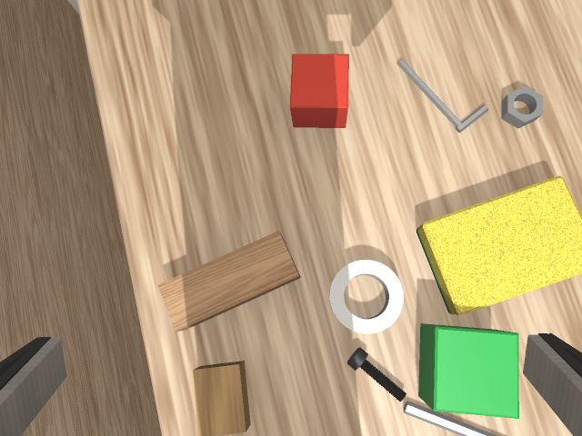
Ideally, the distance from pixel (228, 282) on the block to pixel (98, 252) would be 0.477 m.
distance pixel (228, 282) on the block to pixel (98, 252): 0.896 m
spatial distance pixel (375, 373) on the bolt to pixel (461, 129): 0.197 m
